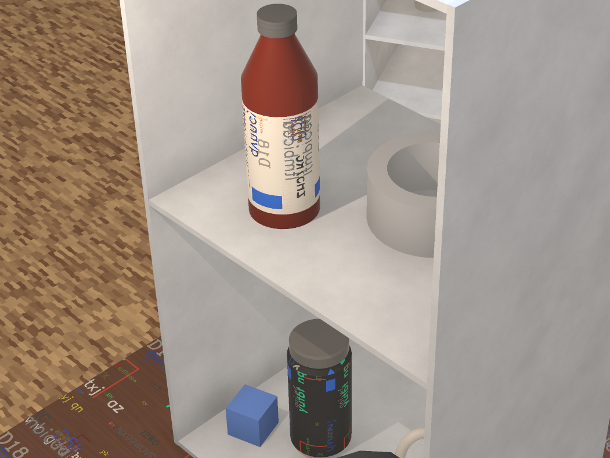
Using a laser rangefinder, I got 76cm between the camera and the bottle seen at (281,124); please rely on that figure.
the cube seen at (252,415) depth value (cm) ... 96
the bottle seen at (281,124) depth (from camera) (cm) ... 76
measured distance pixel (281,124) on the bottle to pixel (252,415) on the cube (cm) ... 28.9
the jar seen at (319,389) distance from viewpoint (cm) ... 91.2
